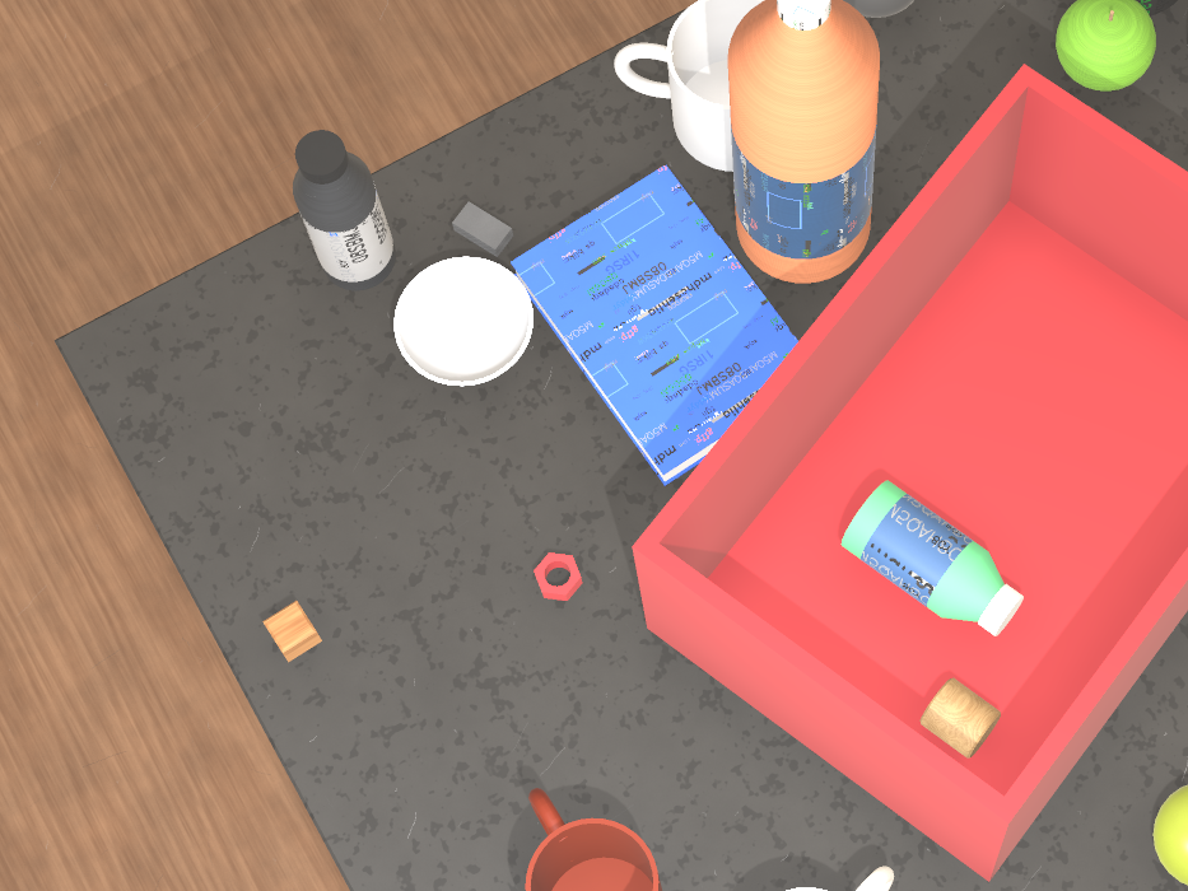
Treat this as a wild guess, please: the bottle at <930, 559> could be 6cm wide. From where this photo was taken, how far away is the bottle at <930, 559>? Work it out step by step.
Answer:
True size ≈ 4.9 cm
Endpoints: (912, 596), (958, 531)
Size in the image = √((958 − 912)² + (596 − 531)²) = 80 px
Focal length ≈ 2820 px
Distance = focal length × true size ÷ size in the image = 2820 × 4.9 ÷ 80 = 172.7 cm
